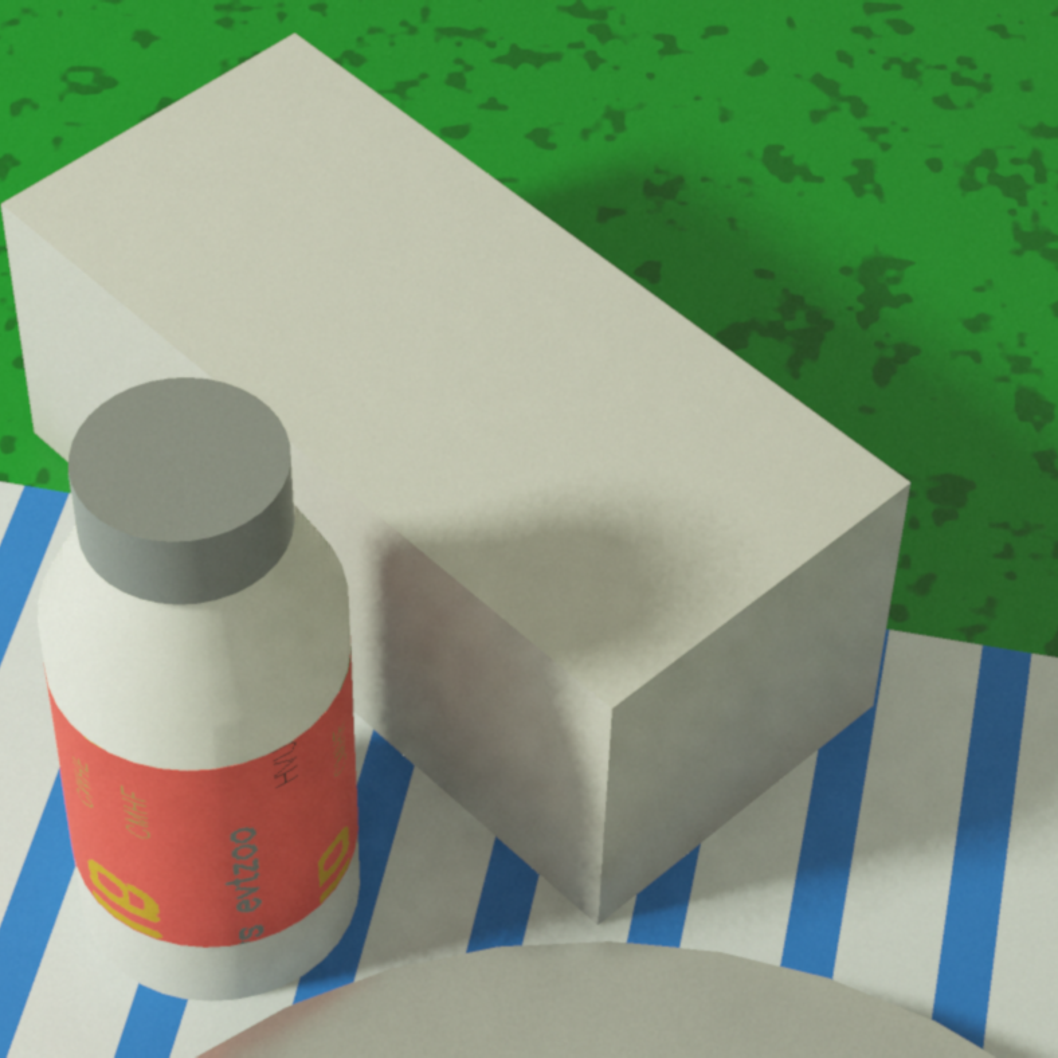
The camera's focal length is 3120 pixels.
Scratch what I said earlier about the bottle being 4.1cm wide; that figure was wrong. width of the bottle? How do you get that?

Depth: about 44.3 cm
Endpoints: (48, 697), (351, 680)
Span in the image = sqrt((351 - 48)^2 + (697 - 680)^2) = 303 px
Real span = depth * span in the image / focal length = 44.3 * 303 / 3120 = 4.3 cm
